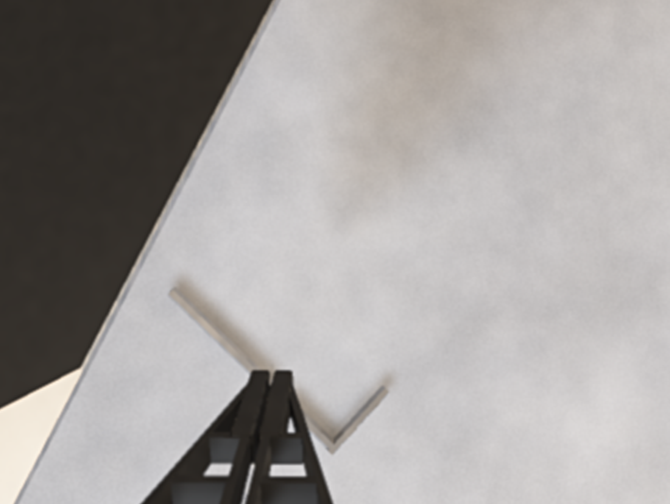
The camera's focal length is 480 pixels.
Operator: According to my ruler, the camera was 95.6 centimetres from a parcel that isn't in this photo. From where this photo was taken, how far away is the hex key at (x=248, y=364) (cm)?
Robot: 16.6
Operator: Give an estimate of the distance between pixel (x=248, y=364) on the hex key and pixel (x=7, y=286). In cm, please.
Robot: 53.4
